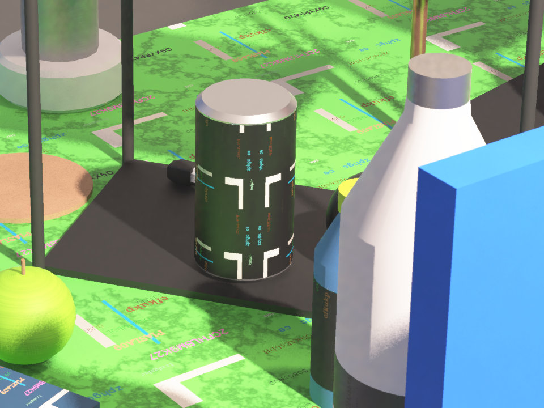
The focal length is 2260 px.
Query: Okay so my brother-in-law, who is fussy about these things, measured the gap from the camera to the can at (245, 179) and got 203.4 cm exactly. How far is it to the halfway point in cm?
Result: Going by the figure you gave, it's 101.7 cm.
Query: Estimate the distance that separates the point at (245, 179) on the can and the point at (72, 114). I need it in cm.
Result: I get 44 cm.
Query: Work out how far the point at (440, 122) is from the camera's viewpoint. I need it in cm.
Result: 147.5 cm.
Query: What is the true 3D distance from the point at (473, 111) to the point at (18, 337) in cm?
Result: I get 69.3 cm.
